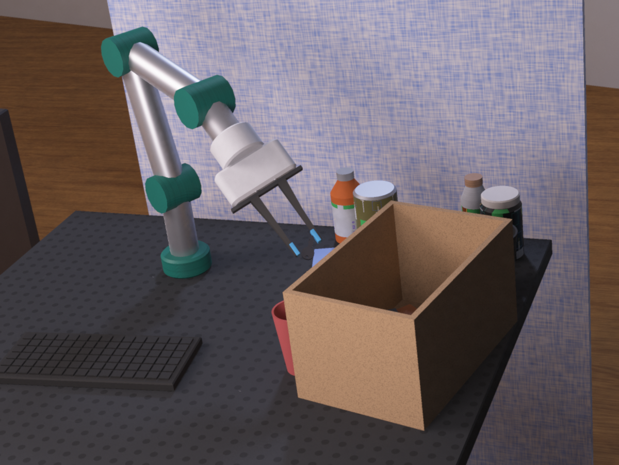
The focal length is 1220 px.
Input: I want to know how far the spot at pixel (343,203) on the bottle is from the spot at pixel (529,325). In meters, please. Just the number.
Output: 0.6
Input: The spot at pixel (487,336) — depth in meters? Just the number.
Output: 1.7
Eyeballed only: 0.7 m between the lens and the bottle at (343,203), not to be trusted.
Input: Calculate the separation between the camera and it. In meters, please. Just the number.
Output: 2.1
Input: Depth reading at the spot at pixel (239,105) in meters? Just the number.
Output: 2.5
